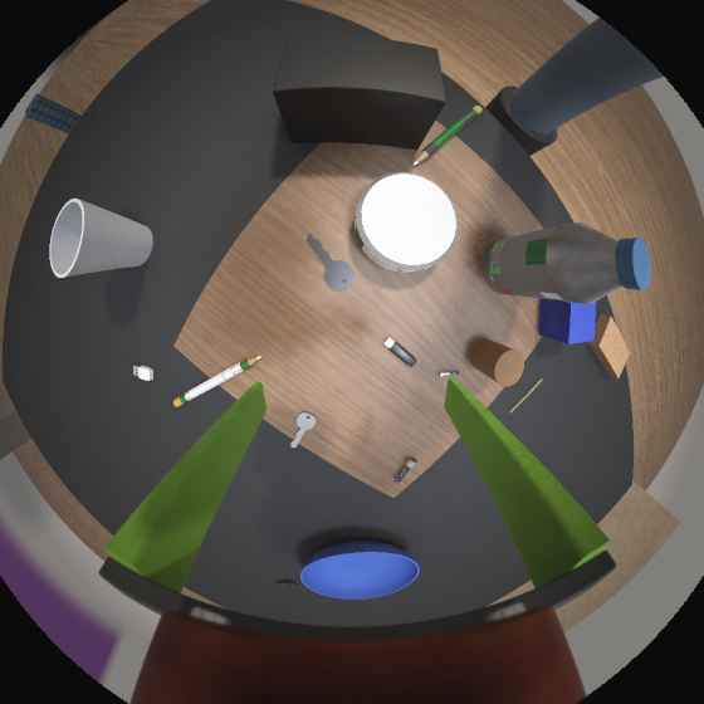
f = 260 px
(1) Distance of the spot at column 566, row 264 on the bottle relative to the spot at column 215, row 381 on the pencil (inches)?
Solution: 12 in
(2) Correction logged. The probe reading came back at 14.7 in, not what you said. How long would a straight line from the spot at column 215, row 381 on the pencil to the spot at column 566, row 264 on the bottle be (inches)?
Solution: 14.7 in
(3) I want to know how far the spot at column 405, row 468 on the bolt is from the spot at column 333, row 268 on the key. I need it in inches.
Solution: 10.7 in
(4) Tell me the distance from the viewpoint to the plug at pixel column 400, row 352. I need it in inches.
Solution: 11.3 in
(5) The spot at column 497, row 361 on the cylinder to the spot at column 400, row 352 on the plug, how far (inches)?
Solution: 4.2 in
